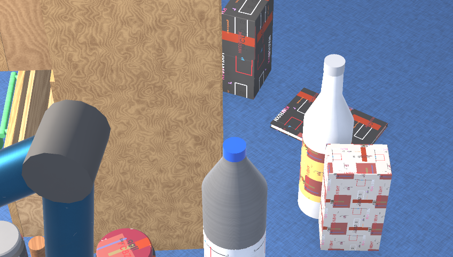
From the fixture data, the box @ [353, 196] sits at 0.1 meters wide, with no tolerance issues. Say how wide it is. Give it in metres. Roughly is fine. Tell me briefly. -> 0.1 meters wide.
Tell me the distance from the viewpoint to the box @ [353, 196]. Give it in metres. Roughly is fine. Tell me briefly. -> It's 1.3 meters away.
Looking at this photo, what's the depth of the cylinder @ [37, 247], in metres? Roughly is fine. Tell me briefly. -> The depth is 1.3 meters.
